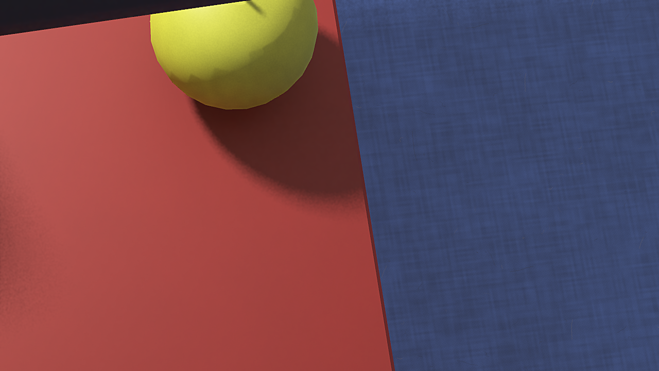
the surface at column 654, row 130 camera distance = 196 centimetres
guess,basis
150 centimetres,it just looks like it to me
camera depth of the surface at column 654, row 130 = 196 centimetres
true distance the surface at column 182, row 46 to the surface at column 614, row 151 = 96 centimetres
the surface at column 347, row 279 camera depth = 109 centimetres
